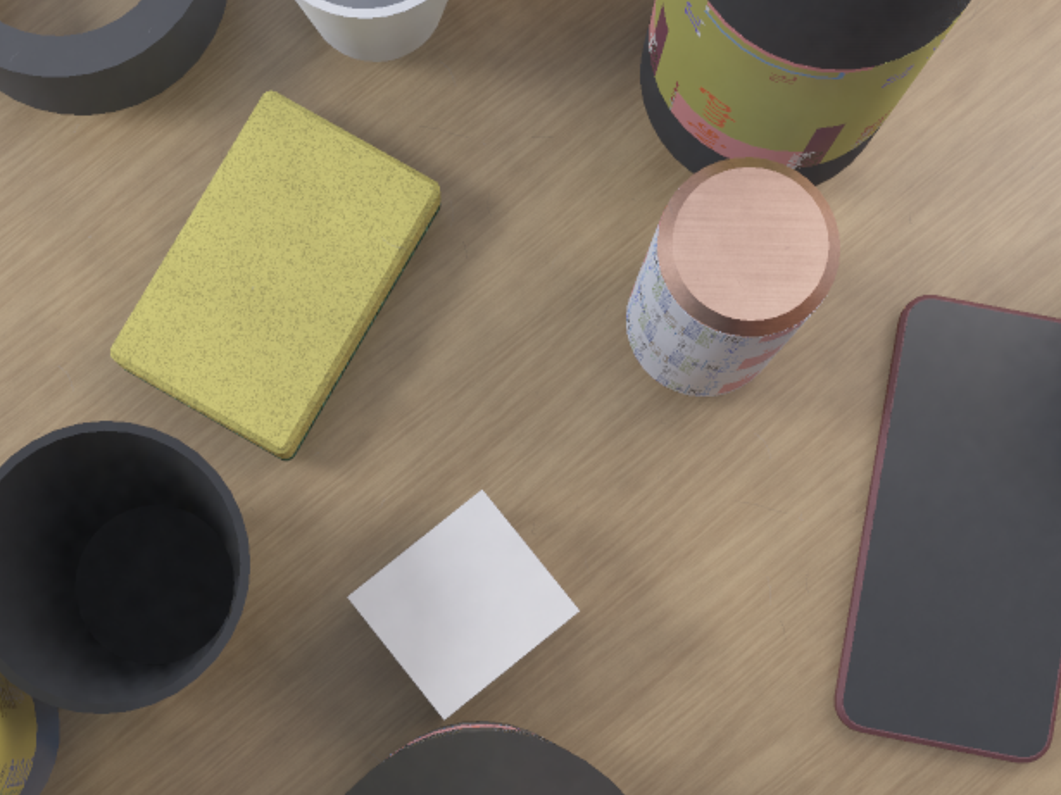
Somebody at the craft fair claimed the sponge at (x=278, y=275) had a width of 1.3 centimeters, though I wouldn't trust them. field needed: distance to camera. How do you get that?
Actual size ~ 7.2 cm
Endpoints: (187, 221), (368, 327)
Size in pixels = sqrt((368 - 187)**2 + (327 - 221)**2) = 210 px
Focal length ~ 2170 px
Depth = focal length * actual size / size in pixels = 2170 * 7.2 / 210 = 74.4 cm
